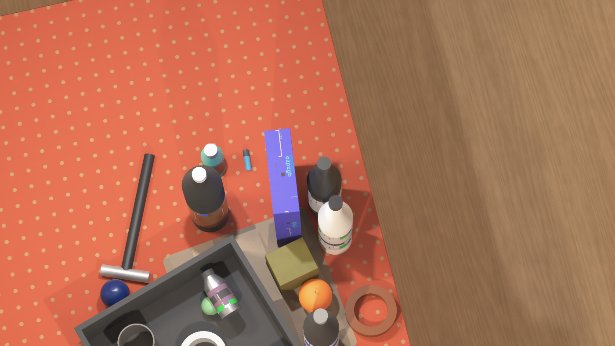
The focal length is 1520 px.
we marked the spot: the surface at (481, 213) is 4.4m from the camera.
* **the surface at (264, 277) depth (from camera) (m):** 3.5
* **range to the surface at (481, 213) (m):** 4.4
